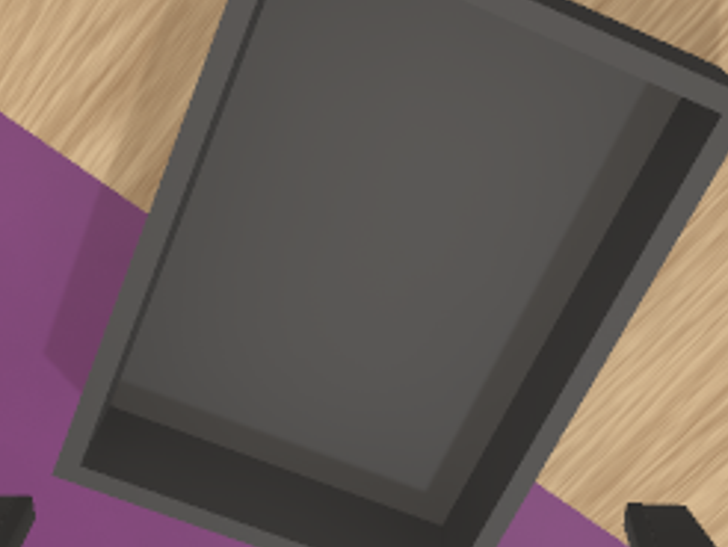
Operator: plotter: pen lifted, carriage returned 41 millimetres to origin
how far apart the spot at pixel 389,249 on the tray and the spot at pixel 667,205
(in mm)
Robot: 66
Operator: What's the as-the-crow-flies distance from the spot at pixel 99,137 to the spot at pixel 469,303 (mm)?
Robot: 96
